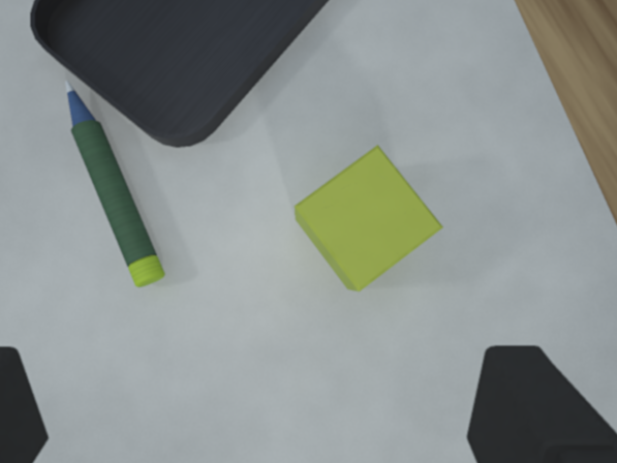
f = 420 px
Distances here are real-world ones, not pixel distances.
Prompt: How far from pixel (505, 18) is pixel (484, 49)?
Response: 2.3 cm

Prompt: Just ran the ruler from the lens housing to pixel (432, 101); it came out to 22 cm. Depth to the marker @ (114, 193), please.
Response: 19.6 cm

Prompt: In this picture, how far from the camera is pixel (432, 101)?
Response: 22 cm

